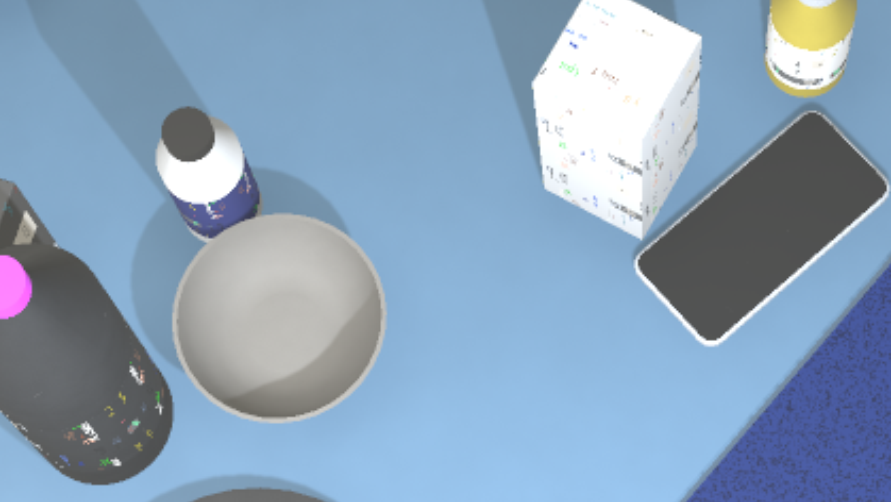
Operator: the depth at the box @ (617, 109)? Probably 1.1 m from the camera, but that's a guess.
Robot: 1.61 m
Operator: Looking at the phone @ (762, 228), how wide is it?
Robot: 0.07 m
